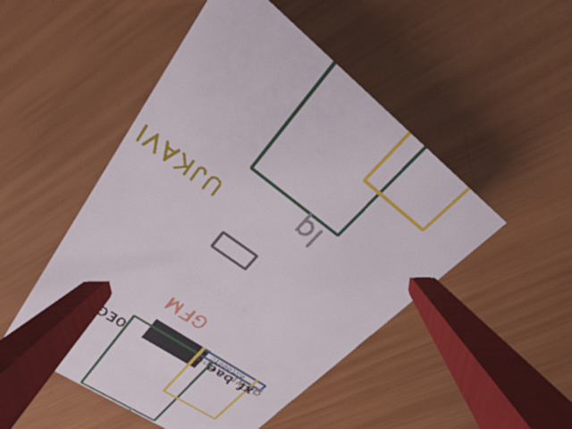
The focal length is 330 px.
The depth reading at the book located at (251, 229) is 142 mm.
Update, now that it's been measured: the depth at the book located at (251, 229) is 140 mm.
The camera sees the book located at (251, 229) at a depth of 140 mm.
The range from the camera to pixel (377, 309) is 154 mm.
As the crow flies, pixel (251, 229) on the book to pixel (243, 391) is 97 mm.
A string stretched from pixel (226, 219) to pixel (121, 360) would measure 102 mm.
